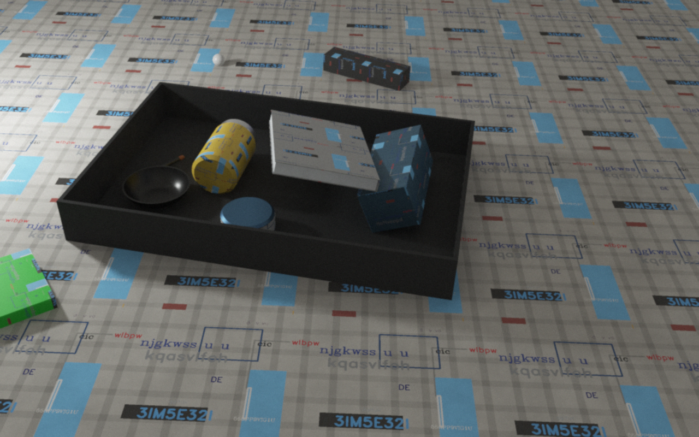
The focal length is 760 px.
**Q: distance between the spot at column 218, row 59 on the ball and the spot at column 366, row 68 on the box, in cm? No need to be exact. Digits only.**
33

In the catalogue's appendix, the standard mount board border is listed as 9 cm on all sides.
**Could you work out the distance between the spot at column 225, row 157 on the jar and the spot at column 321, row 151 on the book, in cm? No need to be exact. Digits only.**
16

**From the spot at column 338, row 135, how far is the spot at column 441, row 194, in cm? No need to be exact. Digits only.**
20

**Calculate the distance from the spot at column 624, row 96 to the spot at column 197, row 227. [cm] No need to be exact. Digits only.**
100

